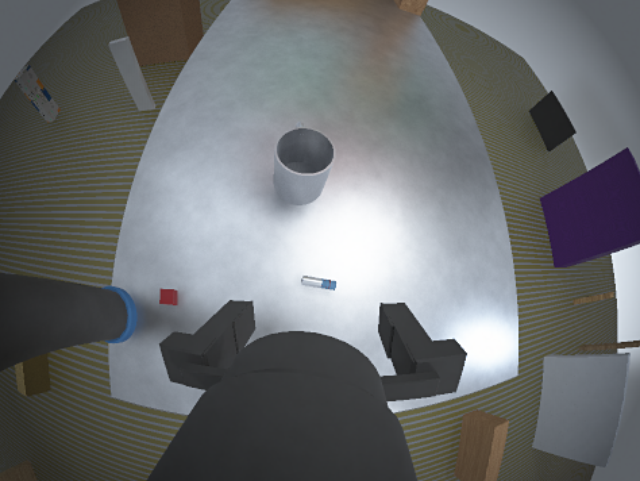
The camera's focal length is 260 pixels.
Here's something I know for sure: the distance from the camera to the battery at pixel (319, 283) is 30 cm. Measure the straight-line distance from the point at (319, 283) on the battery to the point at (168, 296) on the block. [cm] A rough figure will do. About 18 cm.
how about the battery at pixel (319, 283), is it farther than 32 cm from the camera Nope.
